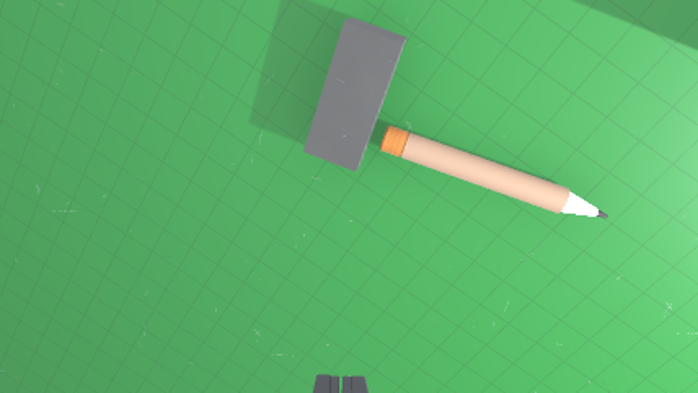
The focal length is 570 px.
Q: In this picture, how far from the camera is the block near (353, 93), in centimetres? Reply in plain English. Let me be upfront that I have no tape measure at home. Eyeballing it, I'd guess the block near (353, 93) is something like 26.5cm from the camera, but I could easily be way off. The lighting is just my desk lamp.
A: It's roughly 27.8 centimeters from the lens.
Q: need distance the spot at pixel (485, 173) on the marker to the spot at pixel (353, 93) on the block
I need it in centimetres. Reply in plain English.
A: Around 7.7 centimeters, point to point.
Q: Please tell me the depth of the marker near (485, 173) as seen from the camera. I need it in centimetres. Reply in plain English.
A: 28.8 centimeters, roughly.
